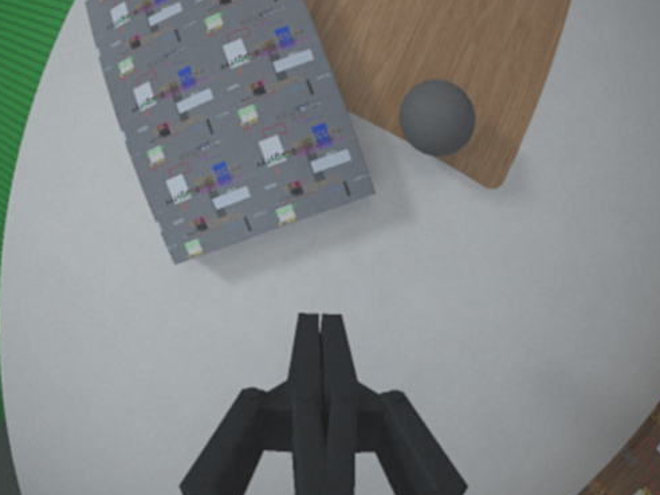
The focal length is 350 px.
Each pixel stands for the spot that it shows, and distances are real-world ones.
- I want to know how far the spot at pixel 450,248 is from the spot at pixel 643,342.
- 391 mm
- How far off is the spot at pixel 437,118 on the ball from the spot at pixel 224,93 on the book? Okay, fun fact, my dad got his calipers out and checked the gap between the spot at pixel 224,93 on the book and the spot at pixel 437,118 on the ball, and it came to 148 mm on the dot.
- 148 mm
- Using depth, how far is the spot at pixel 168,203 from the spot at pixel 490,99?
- 275 mm
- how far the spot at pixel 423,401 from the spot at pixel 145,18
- 441 mm
